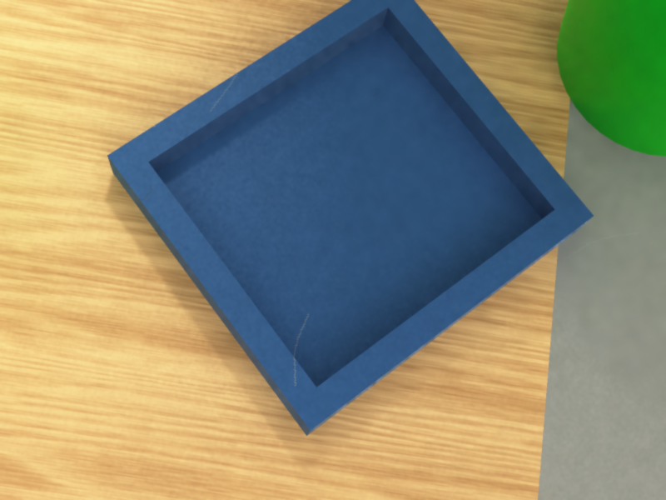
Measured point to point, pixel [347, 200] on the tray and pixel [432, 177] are 1 inch apart.
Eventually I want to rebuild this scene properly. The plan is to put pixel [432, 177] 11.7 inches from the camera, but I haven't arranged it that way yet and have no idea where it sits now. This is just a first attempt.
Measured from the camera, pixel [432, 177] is 11.5 inches away.
